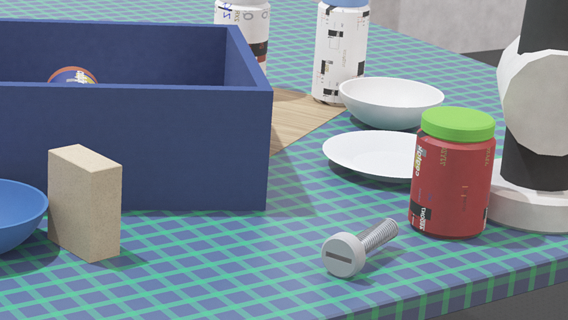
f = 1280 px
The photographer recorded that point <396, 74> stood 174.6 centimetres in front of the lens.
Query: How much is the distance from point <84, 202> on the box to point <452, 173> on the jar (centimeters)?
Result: 33.7 centimetres.
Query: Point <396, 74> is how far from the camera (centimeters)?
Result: 174.6 centimetres.
